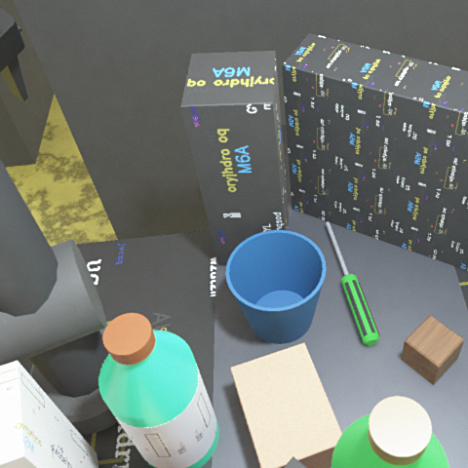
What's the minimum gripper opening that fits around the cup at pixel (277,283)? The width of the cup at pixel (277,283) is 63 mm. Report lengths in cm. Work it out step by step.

Physical span: about 6.3 cm, as given
Answer: 6.3 cm
